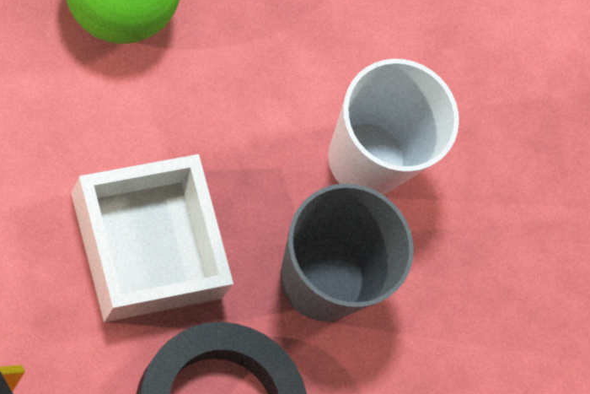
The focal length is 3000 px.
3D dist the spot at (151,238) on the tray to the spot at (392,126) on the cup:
0.19 meters
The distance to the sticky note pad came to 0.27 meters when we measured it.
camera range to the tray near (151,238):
2.05 meters
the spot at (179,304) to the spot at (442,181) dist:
0.22 meters
